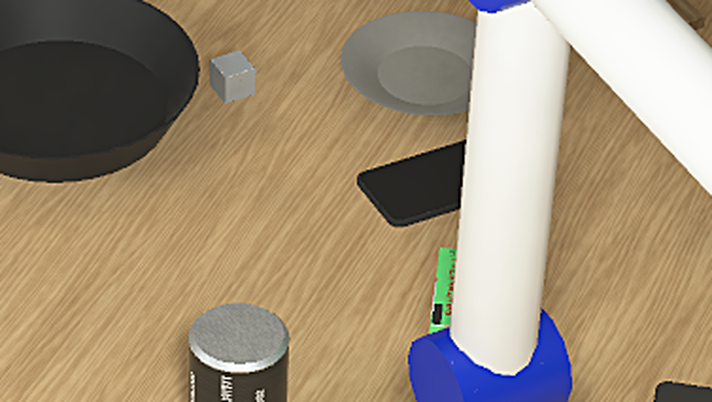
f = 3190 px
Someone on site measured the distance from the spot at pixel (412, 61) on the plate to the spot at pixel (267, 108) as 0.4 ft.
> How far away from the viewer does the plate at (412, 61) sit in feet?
The camera is 7.8 ft from the plate at (412, 61).
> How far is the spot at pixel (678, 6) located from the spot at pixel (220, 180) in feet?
Straight line: 1.3 ft.
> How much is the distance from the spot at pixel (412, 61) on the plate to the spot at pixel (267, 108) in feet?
I get 0.4 ft.
